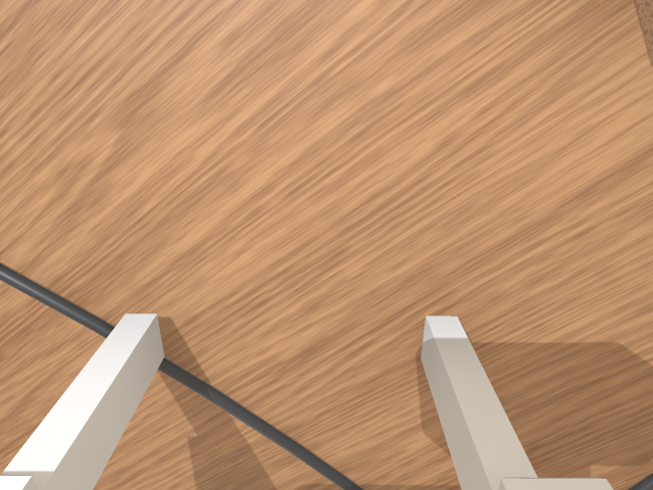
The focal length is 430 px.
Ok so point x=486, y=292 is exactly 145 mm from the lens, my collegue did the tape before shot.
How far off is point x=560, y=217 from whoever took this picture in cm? 13.3 centimeters.
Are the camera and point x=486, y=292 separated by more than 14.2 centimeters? Yes.
